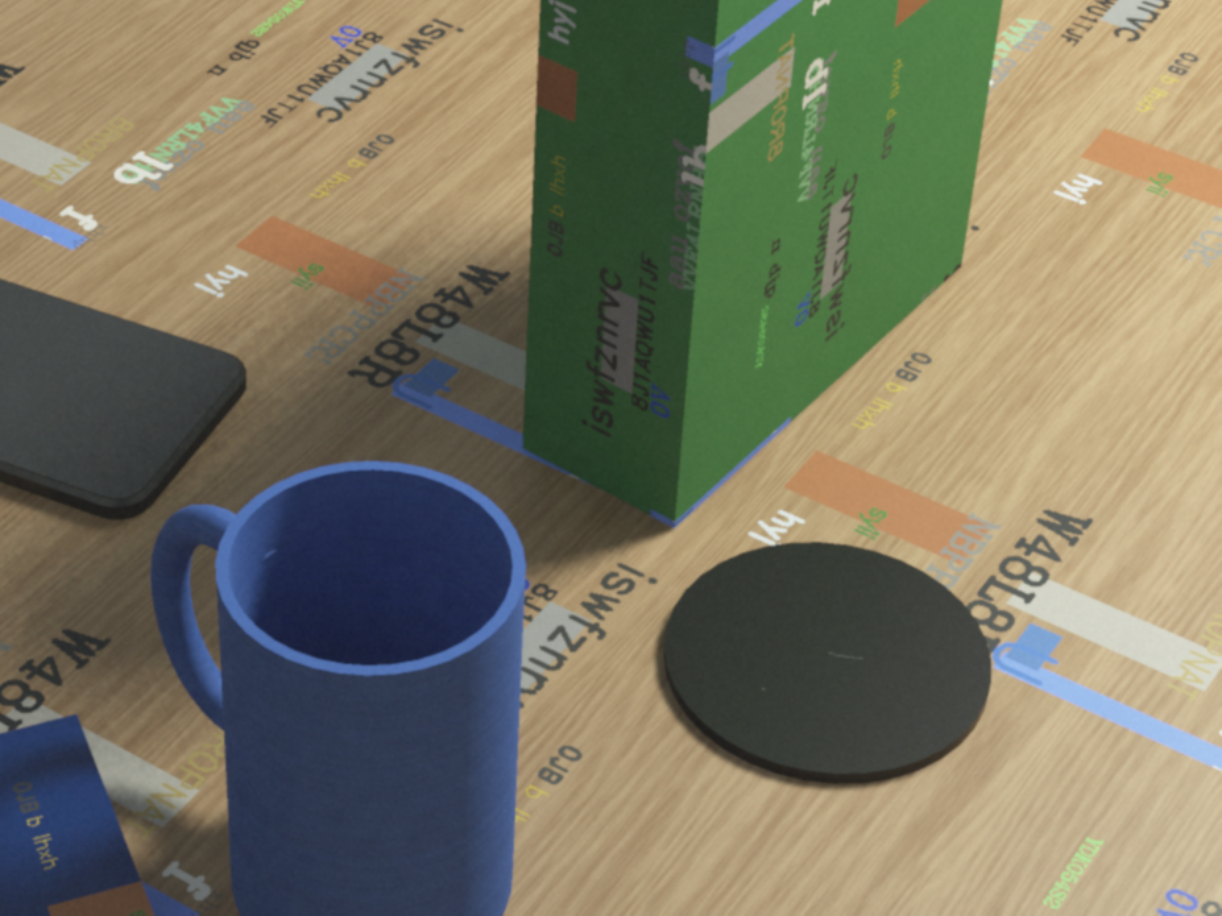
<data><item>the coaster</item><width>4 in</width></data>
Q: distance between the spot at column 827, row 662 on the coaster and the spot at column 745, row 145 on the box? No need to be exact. 6 in
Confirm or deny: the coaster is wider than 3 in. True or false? True
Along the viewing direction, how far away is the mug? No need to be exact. 31 in
